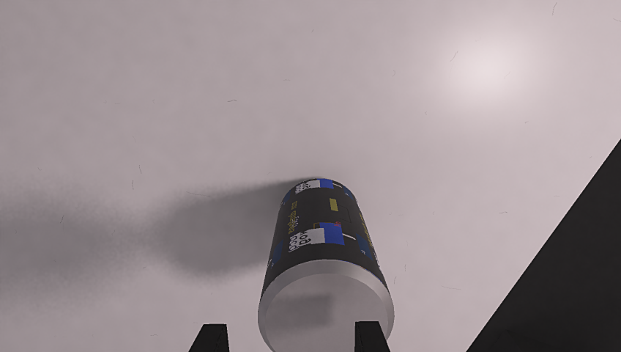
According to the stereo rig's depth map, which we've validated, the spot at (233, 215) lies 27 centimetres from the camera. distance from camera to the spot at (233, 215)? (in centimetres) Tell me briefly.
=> Using the given value, 27 centimetres.
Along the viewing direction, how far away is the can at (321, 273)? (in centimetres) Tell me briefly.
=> Depth: 14.6 centimetres.
